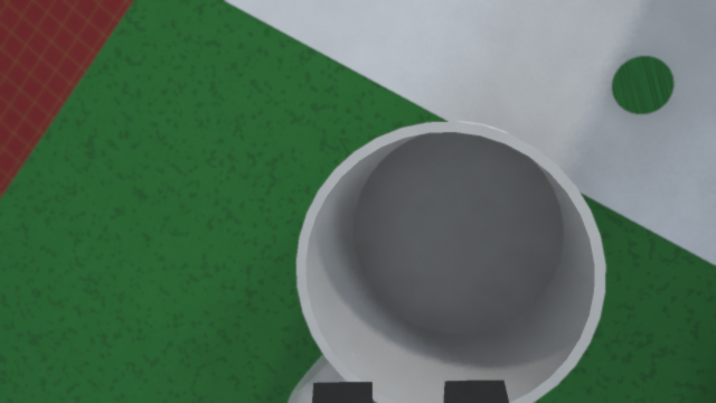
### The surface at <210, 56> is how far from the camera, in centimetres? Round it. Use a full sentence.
The surface at <210, 56> is at a depth of 29 cm.

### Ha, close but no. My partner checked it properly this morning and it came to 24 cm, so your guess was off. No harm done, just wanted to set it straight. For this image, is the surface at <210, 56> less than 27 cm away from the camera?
Yes

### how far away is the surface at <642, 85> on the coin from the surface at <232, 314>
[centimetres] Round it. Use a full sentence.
Between the surface at <642, 85> on the coin and the surface at <232, 314>, the distance is 16 cm.

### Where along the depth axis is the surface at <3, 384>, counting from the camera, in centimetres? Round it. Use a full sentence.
The distance from the camera to the surface at <3, 384> is 27 cm.

